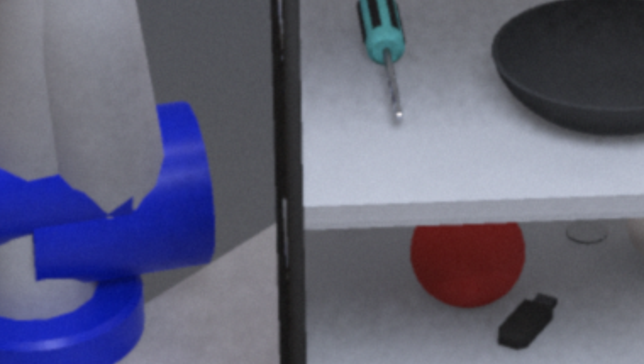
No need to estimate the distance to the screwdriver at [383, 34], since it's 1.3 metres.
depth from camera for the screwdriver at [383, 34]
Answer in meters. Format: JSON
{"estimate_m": 1.3}

